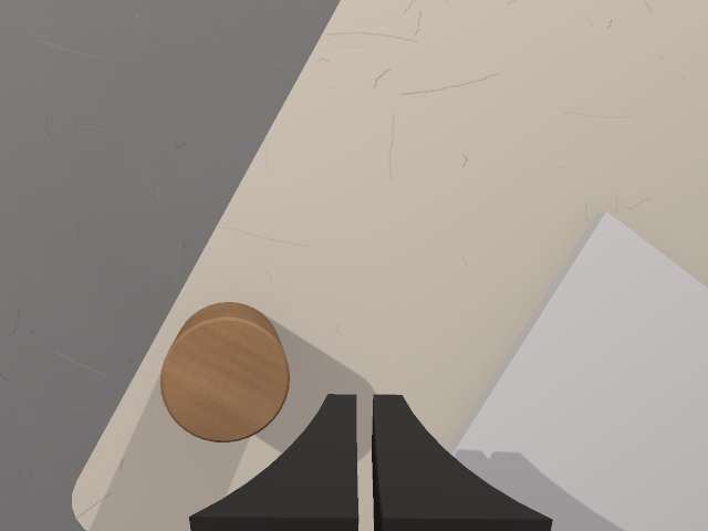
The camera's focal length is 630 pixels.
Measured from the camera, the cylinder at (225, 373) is 155 millimetres away.
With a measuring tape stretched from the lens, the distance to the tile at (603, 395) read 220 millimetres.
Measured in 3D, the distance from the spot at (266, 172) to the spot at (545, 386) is 119 millimetres.
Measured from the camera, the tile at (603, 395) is 220 millimetres away.
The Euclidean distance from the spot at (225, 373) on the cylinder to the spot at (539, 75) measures 143 millimetres.
